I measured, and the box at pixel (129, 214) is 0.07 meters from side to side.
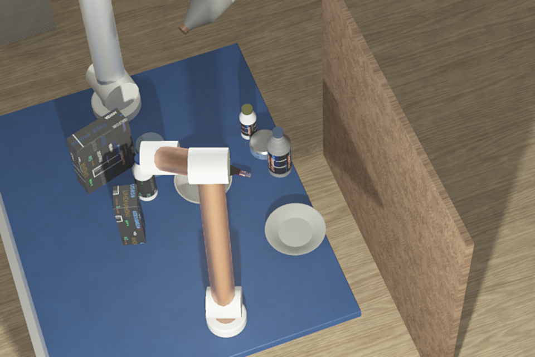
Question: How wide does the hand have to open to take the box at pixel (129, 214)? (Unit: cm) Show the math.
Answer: Physical span = 7.0 cm (your figure)
So the width is 7.0 cm.
